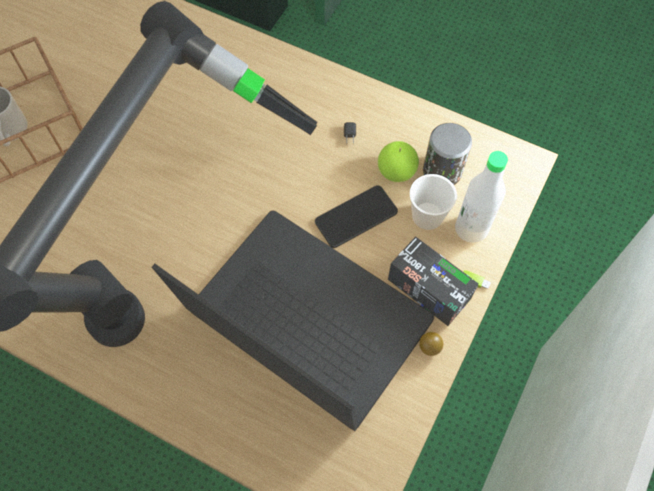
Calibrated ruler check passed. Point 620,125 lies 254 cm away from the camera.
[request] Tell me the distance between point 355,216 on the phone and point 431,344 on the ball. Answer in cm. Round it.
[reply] 28 cm
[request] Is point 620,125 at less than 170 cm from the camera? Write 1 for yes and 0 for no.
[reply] 0
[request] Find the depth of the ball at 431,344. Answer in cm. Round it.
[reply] 122 cm
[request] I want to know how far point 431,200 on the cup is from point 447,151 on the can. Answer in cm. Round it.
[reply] 11 cm
